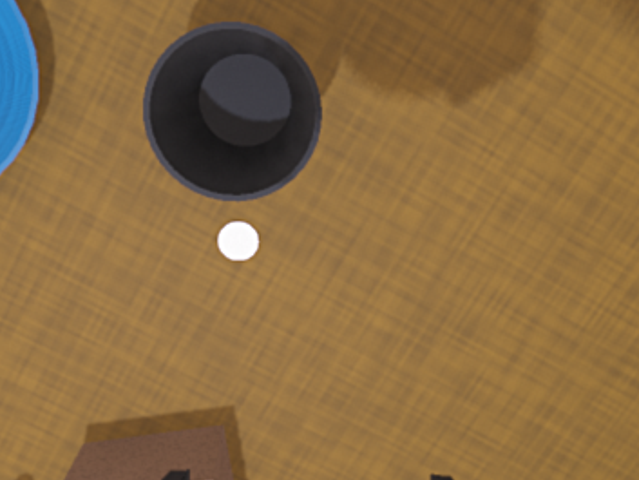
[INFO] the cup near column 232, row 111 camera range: 37.7 centimeters
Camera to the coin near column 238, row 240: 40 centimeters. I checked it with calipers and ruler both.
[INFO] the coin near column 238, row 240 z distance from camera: 40 centimeters
